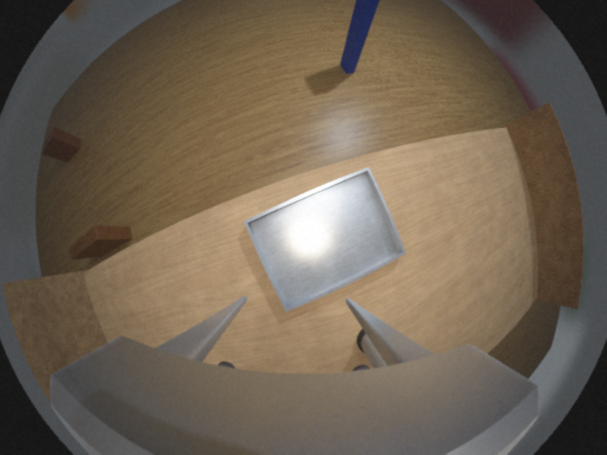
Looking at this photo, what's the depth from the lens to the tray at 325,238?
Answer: Approx. 0.463 metres.
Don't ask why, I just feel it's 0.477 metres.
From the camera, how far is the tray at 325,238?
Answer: Approx. 0.463 metres.
